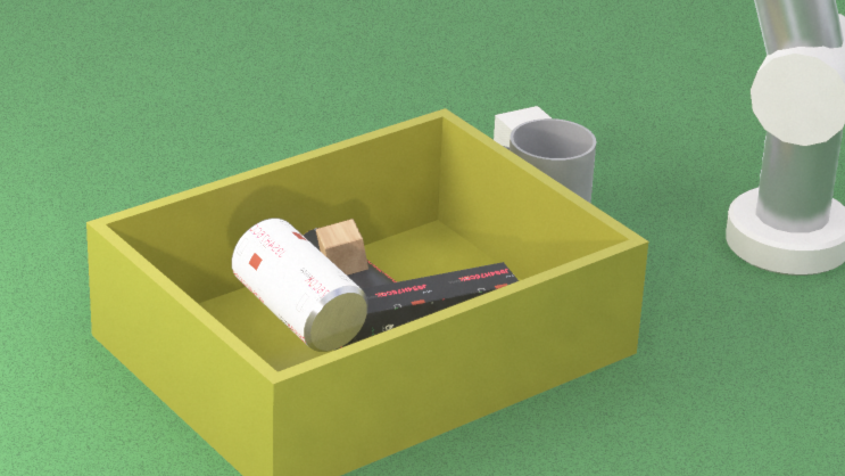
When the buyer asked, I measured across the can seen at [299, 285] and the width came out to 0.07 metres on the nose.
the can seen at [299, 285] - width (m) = 0.07
